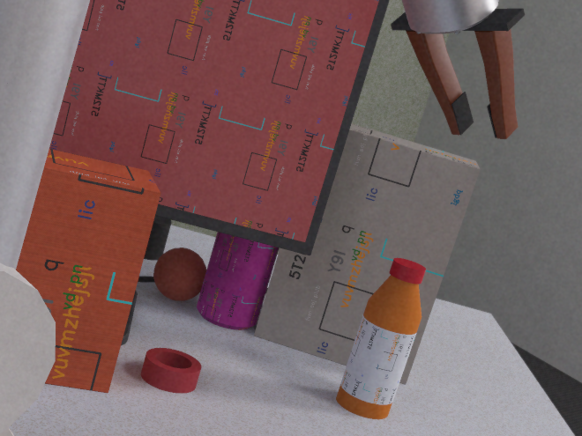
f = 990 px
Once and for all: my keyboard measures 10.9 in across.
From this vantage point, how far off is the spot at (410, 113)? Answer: 181.7 in
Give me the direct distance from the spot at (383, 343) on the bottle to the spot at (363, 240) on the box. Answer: 5.5 in
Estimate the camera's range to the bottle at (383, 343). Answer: 34.4 in
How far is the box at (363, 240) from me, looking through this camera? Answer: 38.6 in
